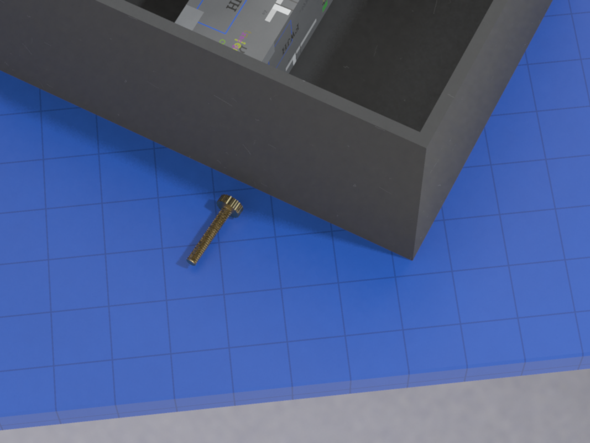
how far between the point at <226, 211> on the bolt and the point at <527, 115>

Roughly 0.24 meters

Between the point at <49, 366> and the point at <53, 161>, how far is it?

Roughly 0.16 meters

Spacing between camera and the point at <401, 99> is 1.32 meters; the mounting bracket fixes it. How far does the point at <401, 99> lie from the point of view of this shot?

1.32 meters

